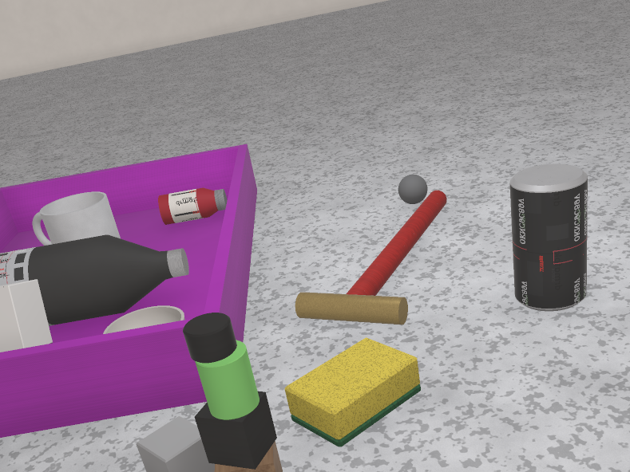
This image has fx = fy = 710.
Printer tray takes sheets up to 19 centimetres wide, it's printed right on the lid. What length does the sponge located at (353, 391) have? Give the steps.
Distance ≈ 56.0 cm
Edges: (300, 424), (411, 355)
Apparent size = √((411 - 300)² + (424 - 355)²) = 131 px
Real size = distance × apparent size / focal length = 56.0 × 131 / 710 = 10.3 cm
